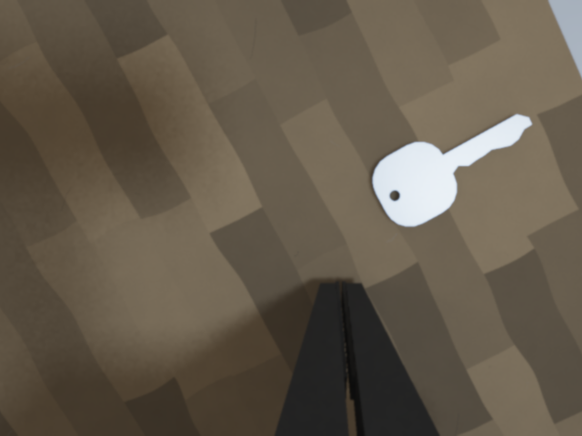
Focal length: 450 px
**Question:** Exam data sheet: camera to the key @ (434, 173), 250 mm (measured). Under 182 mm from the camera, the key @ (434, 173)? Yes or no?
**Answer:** No

